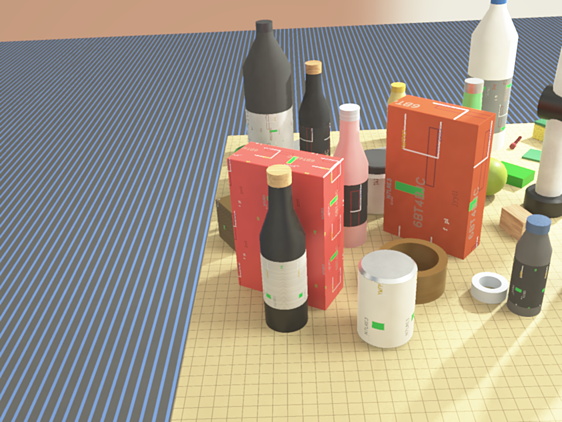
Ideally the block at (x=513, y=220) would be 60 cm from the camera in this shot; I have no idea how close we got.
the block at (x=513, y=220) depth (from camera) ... 103.3 cm
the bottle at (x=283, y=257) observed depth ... 80.1 cm
